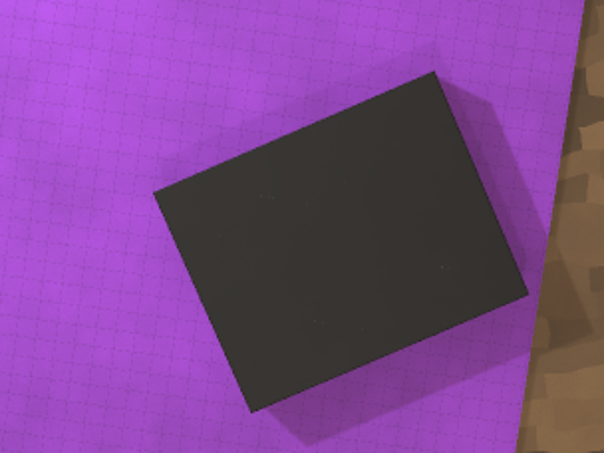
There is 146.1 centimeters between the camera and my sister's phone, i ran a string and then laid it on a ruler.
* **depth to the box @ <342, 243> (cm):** 38.8
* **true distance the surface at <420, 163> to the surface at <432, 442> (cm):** 12.6
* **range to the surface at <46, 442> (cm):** 42.4
